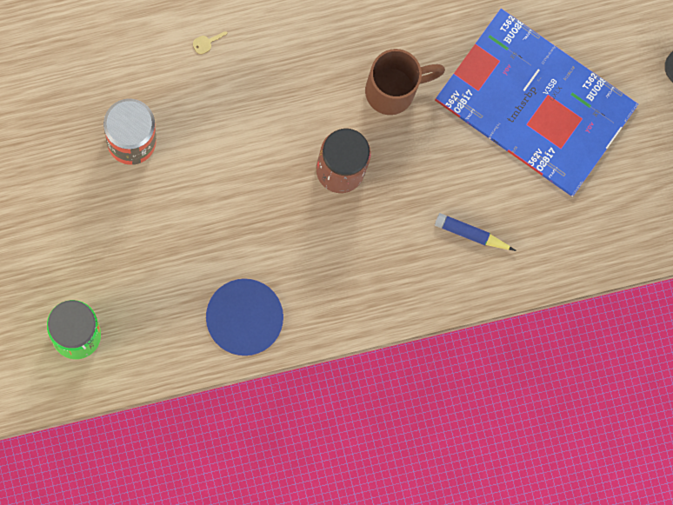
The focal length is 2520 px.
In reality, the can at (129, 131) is 0.06 metres wide.
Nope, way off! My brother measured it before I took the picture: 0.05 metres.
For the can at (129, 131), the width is 0.05 metres.
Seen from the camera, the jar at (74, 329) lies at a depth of 2.5 metres.
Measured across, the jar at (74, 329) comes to 0.05 metres.
